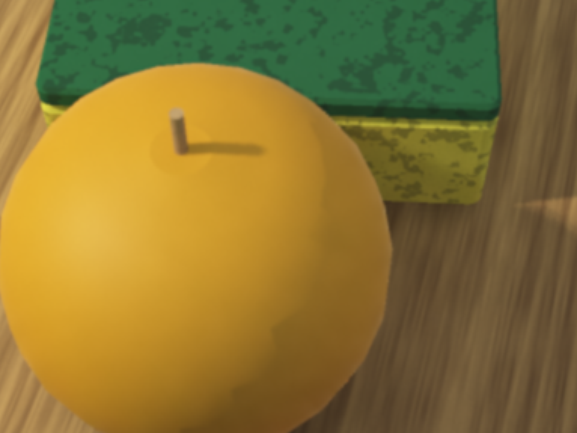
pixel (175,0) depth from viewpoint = 27.8 cm
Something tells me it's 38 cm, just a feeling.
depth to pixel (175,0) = 27.8 cm
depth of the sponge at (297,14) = 27.5 cm
